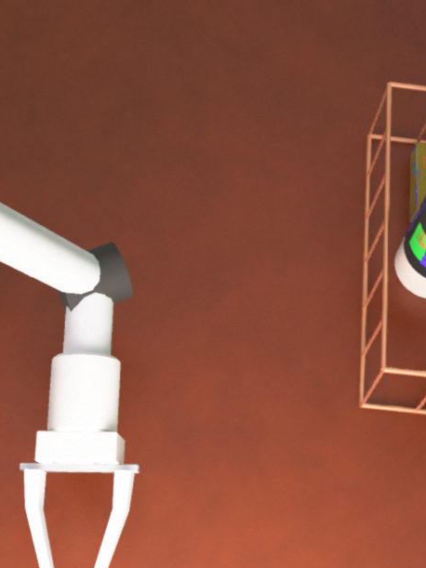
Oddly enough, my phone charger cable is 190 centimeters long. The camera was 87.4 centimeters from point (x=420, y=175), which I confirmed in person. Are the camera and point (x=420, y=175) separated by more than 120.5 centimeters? no
